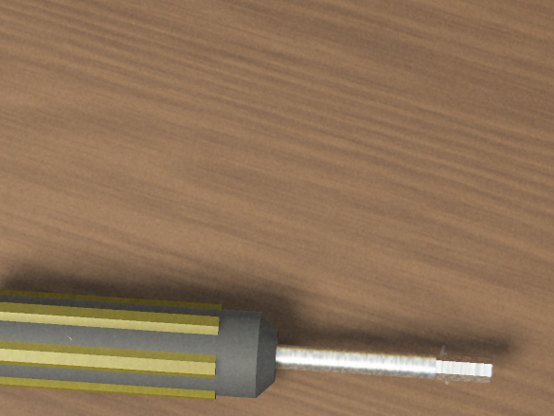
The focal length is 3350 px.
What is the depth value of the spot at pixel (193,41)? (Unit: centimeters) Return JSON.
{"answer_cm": 59.7}
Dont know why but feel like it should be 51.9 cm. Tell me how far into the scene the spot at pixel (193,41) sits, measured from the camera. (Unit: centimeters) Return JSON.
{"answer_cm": 59.7}
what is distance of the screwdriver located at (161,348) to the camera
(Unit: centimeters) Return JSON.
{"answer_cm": 57.7}
